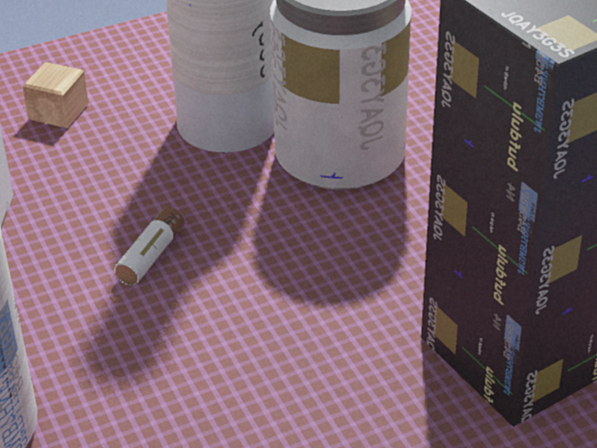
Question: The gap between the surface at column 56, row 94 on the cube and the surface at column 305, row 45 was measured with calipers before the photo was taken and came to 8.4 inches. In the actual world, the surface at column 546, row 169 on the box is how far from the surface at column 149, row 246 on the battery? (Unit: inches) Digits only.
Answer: 12.2

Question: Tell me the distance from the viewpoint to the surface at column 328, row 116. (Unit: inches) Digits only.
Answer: 35.5

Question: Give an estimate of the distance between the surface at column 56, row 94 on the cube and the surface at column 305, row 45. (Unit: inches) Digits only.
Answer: 8.4

